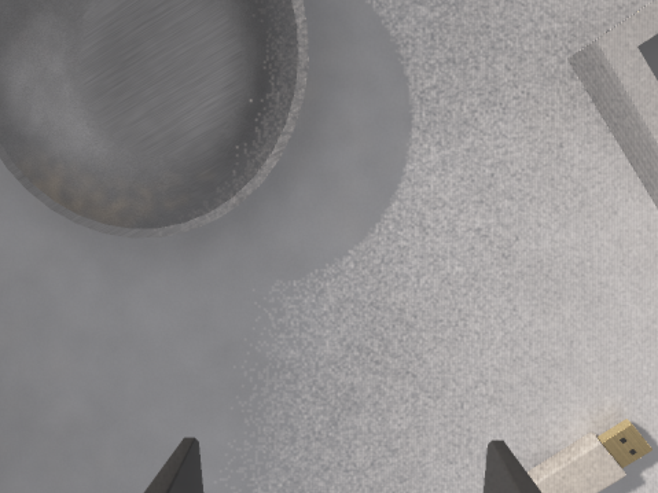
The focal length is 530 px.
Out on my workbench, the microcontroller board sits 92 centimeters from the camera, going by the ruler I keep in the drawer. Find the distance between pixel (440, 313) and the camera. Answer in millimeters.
Approx. 186 millimetres
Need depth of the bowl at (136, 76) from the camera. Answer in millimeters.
Approx. 184 millimetres
